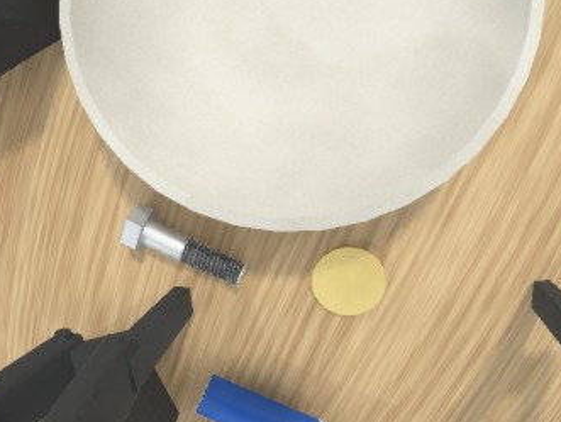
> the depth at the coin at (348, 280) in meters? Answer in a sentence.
Measured from the camera, the coin at (348, 280) is 0.135 meters away.
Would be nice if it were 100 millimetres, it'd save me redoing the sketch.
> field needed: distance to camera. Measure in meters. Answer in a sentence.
The distance between the lens and the coin at (348, 280) is 0.135 meters.
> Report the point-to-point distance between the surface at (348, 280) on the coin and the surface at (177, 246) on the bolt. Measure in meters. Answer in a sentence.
From the surface at (348, 280) on the coin to the surface at (177, 246) on the bolt it is 0.049 meters.
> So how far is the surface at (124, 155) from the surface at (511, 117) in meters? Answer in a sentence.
Between the surface at (124, 155) and the surface at (511, 117), the distance is 0.1 meters.
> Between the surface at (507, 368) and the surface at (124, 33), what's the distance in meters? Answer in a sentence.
The direct distance between the surface at (507, 368) and the surface at (124, 33) works out to 0.151 meters.
